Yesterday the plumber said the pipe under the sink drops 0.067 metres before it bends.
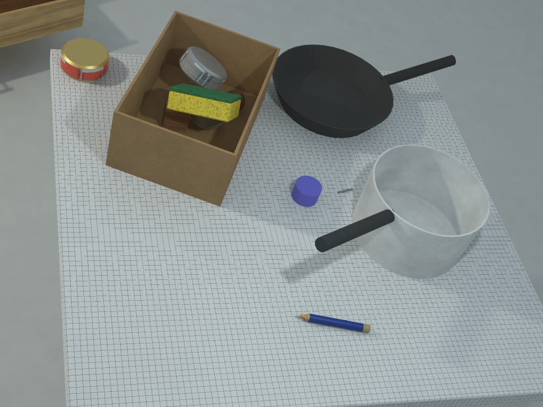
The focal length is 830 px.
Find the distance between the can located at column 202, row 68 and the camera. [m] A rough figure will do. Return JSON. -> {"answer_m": 1.4}
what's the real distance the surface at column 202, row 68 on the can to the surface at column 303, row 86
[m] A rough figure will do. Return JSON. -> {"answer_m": 0.3}
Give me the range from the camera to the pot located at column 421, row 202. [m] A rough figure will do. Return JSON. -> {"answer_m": 1.5}
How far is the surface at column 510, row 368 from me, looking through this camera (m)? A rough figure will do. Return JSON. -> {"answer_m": 1.3}
